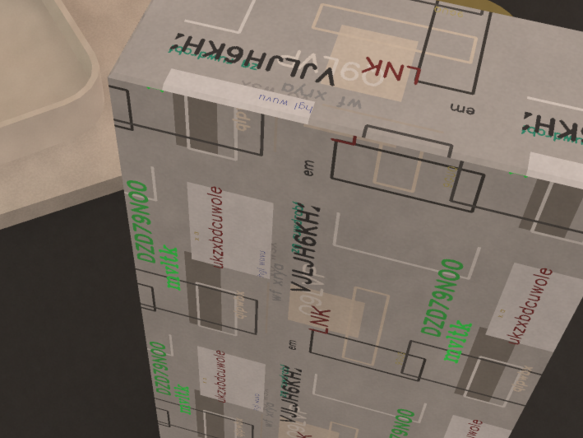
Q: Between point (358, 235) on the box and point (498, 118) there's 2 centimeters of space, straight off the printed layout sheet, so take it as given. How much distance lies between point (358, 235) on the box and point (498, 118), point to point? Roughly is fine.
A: 2 centimeters
